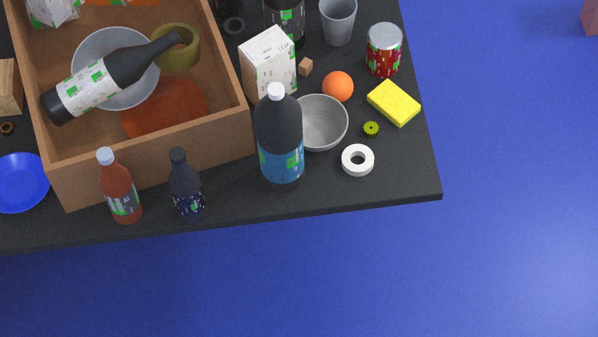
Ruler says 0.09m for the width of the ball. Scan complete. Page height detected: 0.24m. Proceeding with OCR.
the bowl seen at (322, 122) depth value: 2.77m
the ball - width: 0.09m
